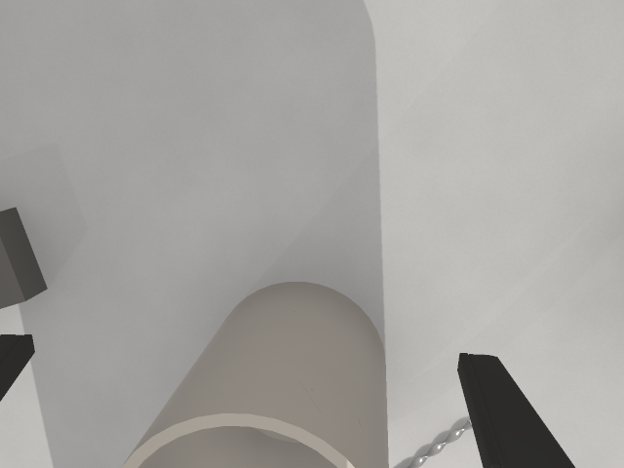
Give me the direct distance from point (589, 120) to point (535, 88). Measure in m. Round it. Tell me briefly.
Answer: The Euclidean distance from point (589, 120) to point (535, 88) measures 0.02 m.
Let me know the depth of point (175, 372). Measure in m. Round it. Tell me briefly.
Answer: In camera coordinates, point (175, 372) has a depth of 0.27 m.
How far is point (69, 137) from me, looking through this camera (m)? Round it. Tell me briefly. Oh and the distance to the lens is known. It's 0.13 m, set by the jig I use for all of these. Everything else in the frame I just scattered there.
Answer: Point (69, 137) has a depth from the camera of 0.13 m.
